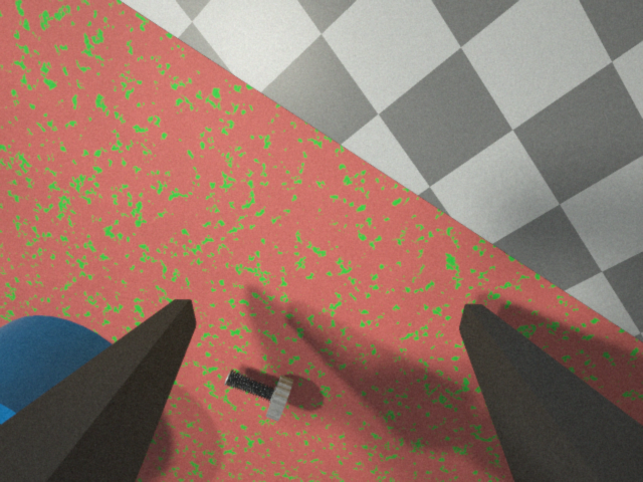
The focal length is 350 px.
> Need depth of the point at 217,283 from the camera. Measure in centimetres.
16
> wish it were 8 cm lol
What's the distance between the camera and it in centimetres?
16
